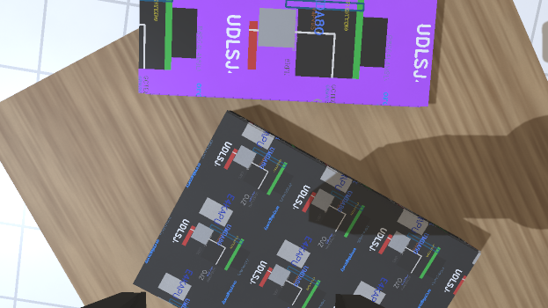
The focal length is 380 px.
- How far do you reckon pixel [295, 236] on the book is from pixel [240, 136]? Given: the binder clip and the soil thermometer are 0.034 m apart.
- About 0.068 m
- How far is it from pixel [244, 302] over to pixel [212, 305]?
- About 0.019 m
